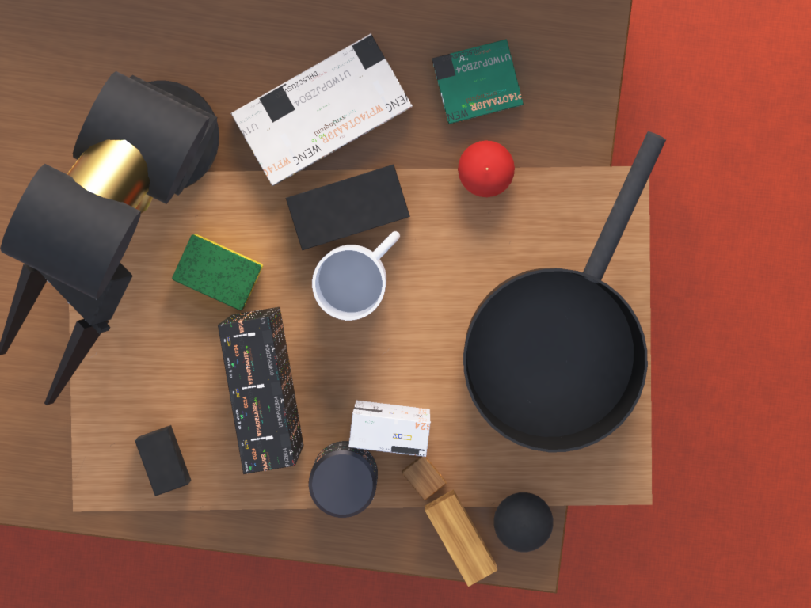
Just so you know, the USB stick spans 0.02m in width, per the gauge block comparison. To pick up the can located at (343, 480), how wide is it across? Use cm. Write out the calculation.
Distance from the camera ≈ 283.9 cm
Endpoints: (313, 465), (374, 494)
Apparent span = √((374 − 313)² + (494 − 465)²) = 68 px
Focal length ≈ 2610 px
True span = distance from the camera × apparent span / focal length = 283.9 × 68 / 2610 = 7.4 cm
